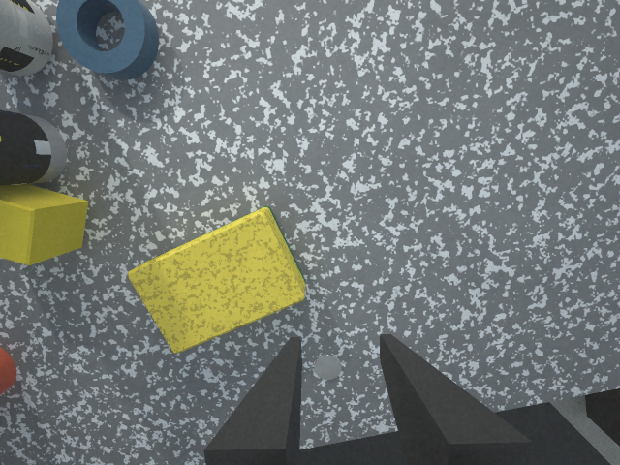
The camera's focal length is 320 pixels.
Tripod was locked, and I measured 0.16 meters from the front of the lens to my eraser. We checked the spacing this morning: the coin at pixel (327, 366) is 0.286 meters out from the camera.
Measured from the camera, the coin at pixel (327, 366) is 0.286 meters away.
